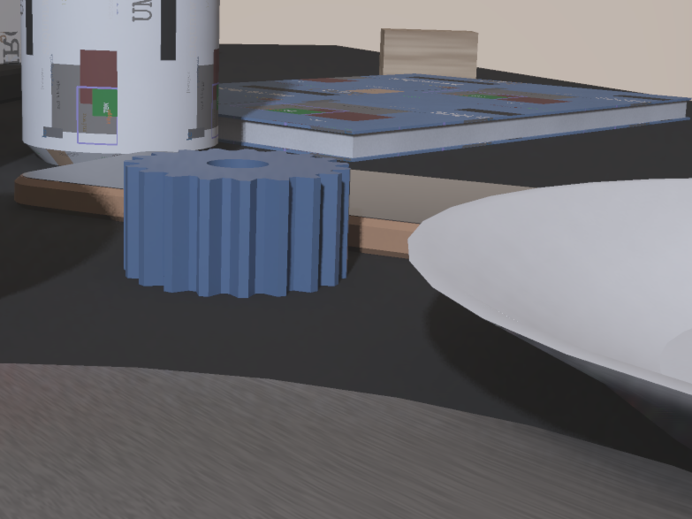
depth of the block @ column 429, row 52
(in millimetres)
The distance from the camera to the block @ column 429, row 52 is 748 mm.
748
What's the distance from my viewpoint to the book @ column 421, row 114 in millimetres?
495
